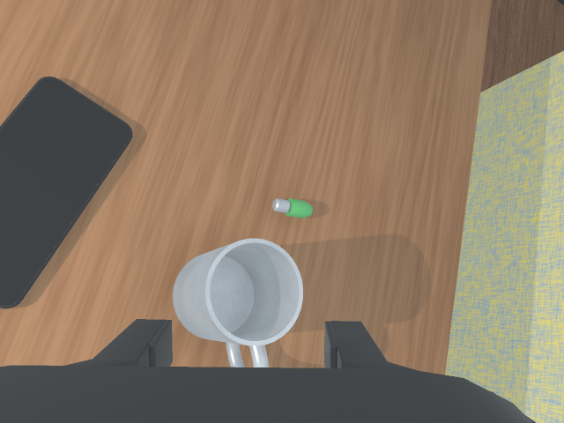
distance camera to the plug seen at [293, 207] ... 416 millimeters
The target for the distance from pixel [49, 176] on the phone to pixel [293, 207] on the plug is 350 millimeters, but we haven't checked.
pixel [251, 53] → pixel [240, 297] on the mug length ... 221 millimeters
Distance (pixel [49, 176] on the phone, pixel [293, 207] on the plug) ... 190 millimeters
